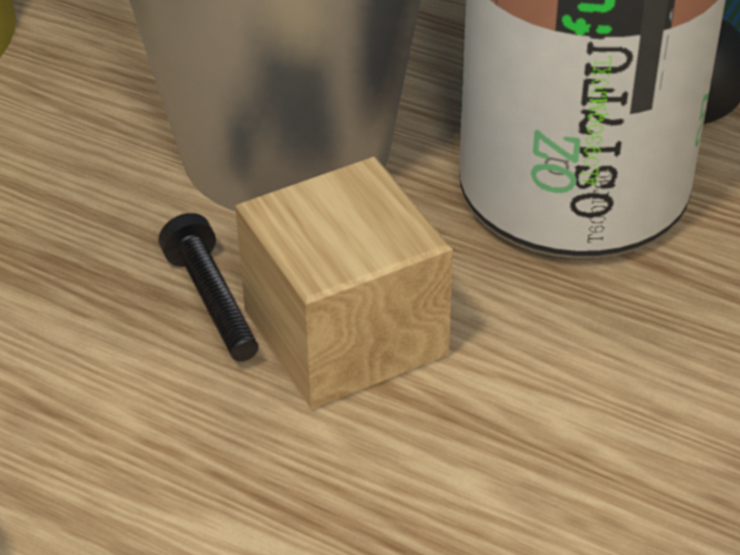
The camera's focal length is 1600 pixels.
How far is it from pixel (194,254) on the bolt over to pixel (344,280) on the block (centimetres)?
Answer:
6.5 cm.
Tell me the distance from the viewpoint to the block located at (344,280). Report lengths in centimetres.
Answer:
38.2 cm.
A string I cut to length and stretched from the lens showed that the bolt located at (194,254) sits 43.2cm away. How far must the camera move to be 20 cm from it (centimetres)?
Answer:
23.2 cm.
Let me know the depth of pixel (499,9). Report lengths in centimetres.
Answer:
39.8 cm.
